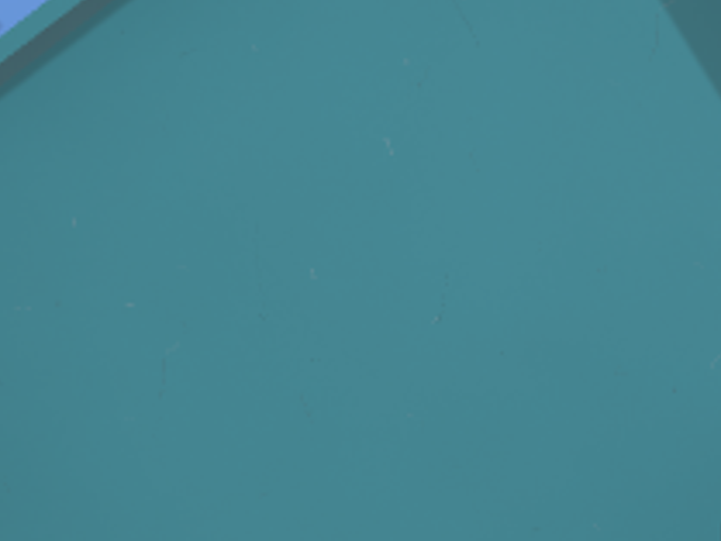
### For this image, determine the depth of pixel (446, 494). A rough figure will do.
Its depth is about 6 inches.

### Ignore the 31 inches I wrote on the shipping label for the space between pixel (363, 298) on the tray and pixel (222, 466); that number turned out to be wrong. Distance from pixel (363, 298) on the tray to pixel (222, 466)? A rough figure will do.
It's about 1 inch.

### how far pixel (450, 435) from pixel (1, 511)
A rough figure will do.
Somewhere around 2 inches.

